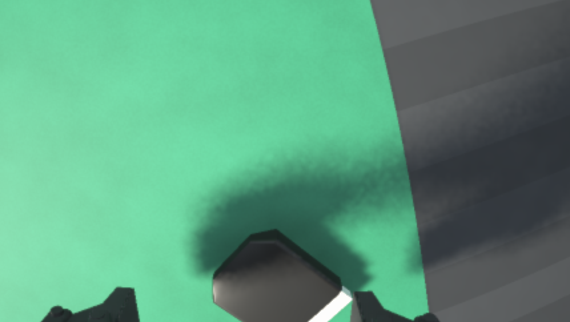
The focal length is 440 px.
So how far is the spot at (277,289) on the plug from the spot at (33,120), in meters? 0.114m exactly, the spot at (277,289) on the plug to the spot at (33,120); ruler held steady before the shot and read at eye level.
0.114
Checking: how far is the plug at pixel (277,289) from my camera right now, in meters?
0.162
